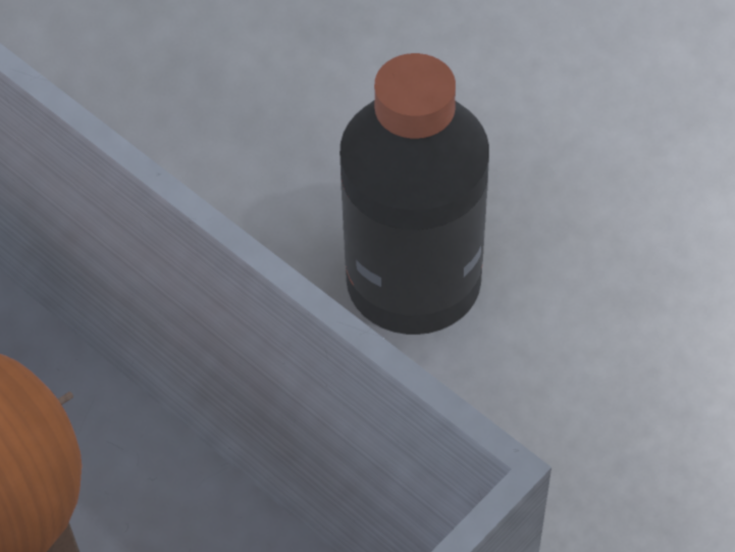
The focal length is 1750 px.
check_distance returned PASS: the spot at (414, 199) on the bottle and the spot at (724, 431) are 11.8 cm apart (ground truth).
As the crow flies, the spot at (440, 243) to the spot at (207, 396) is 7.8 cm.
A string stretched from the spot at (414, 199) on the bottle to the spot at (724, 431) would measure 11.8 cm.
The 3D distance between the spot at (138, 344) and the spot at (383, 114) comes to 9.6 cm.
